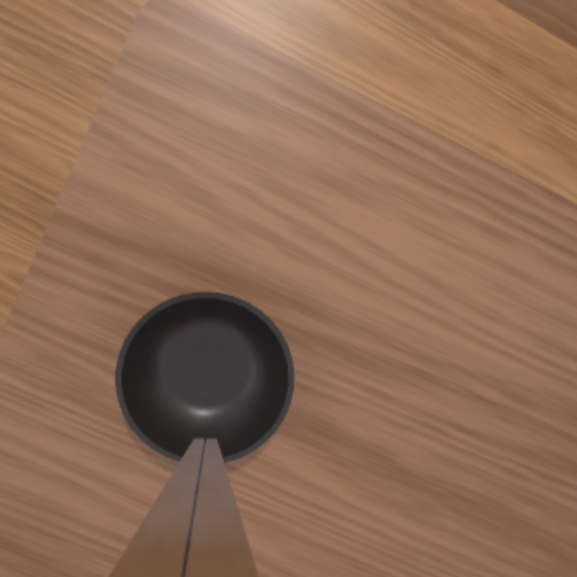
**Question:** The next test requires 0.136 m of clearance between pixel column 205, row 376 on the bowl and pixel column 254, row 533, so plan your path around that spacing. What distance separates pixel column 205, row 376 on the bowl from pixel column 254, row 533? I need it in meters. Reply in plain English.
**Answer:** Roughly 0.1 m.

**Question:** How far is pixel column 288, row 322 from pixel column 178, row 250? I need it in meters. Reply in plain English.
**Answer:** Roughly 0.073 m in a straight line.

